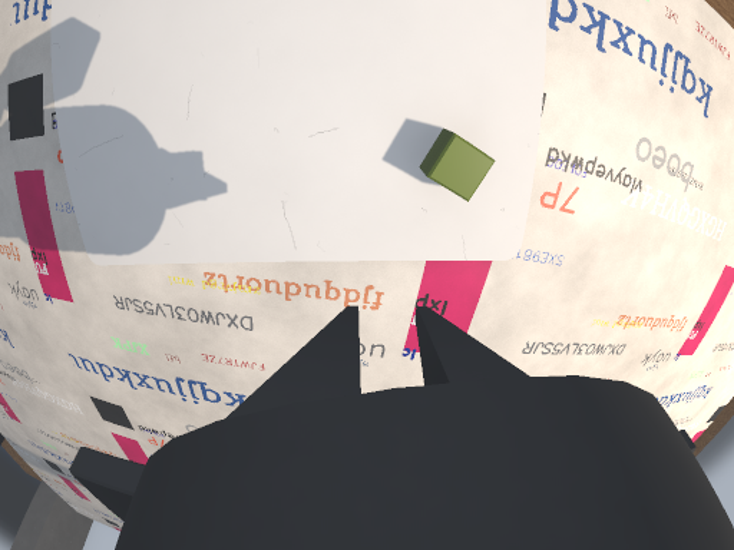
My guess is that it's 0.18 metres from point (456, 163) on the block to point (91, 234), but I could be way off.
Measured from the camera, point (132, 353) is 0.243 metres away.
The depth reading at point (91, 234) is 0.187 metres.
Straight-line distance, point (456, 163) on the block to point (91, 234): 0.239 metres.
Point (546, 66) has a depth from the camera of 0.147 metres.
